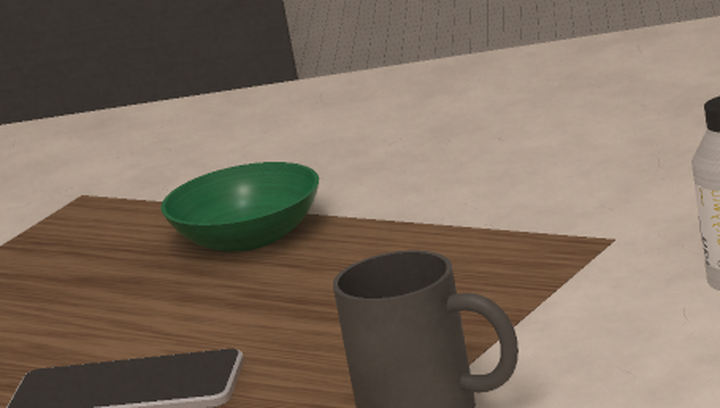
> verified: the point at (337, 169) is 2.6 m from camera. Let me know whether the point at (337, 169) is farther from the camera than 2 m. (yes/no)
yes
